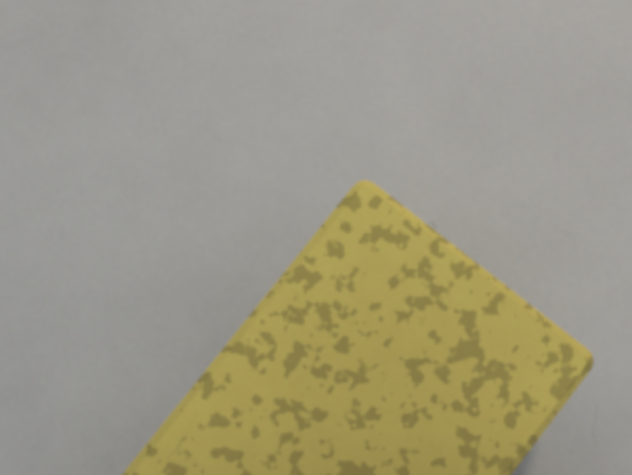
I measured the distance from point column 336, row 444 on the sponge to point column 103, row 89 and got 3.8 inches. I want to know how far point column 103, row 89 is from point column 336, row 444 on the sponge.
3.8 inches
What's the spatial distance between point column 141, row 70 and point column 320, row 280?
Roughly 2.8 inches
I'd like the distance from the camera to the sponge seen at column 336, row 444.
Roughly 7.5 inches
